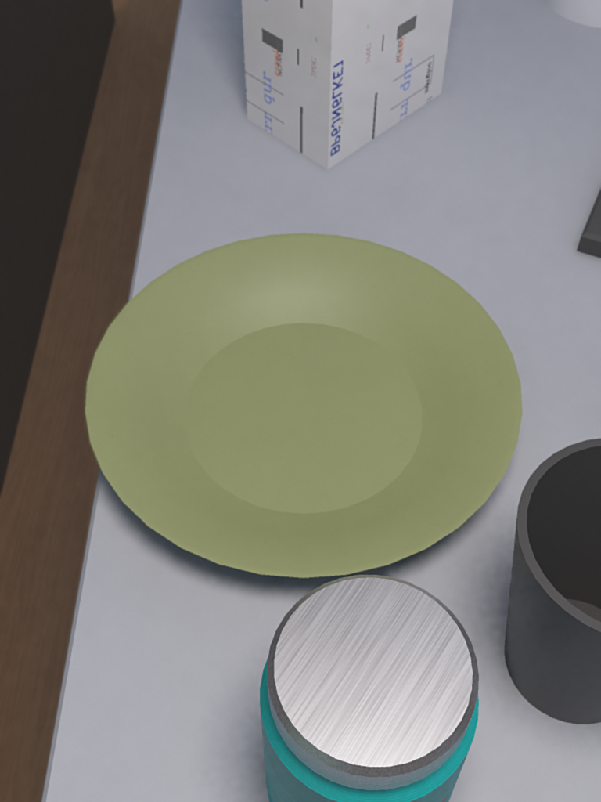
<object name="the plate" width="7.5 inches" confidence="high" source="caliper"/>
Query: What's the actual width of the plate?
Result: 7.5 inches
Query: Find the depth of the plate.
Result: about 18.4 inches
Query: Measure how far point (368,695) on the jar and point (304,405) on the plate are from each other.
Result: about 8 inches
